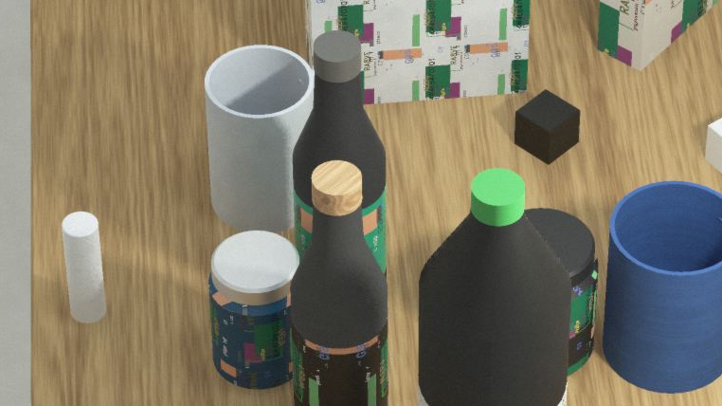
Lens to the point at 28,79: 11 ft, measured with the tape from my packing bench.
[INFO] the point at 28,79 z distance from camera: 11 ft
